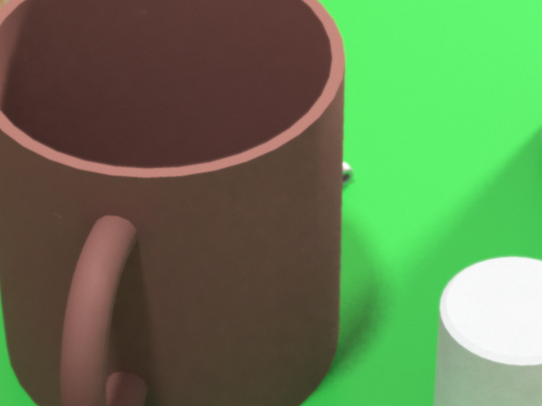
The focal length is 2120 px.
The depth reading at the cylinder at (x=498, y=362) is 0.482 meters.
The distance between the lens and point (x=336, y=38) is 0.493 meters.
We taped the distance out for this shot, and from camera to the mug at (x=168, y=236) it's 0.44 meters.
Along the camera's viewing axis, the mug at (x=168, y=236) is 0.44 meters out.
